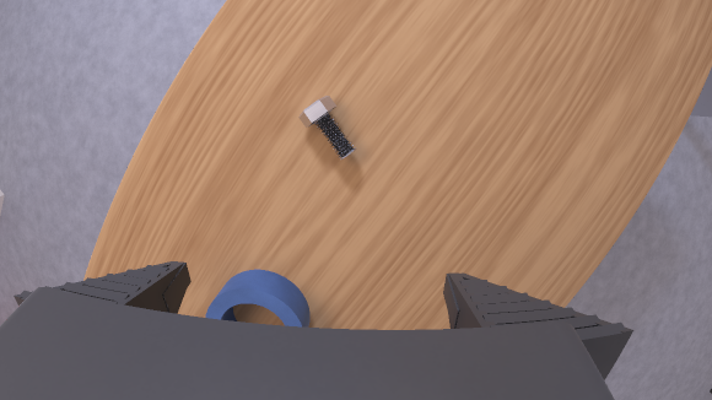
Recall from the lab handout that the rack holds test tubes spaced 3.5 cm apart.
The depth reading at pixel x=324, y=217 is 38.2 cm.
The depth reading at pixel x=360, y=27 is 33.9 cm.
